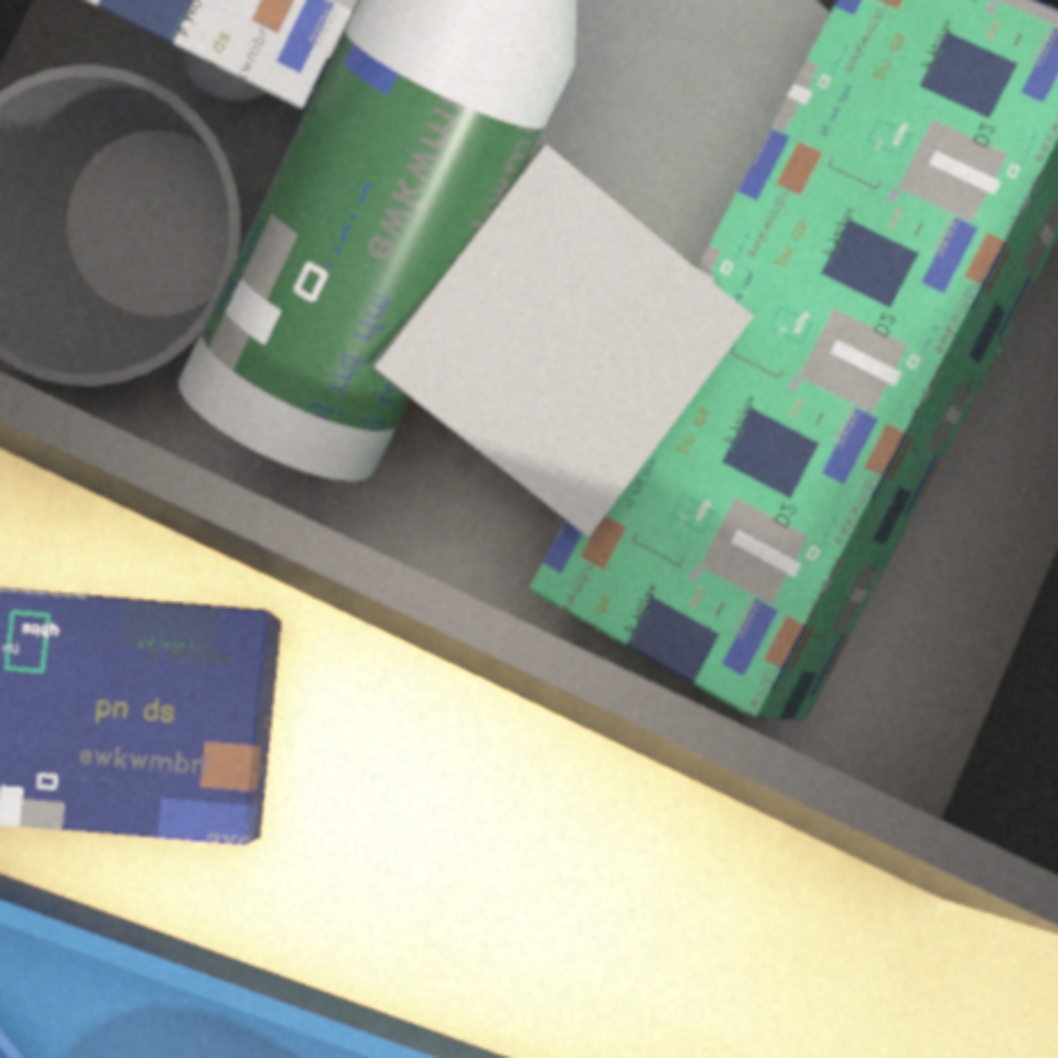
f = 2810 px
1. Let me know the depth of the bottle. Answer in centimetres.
around 70.9 centimetres
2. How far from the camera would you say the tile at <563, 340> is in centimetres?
around 73.1 centimetres
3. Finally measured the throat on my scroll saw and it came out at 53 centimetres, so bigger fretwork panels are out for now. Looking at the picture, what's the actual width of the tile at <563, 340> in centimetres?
around 7.3 centimetres
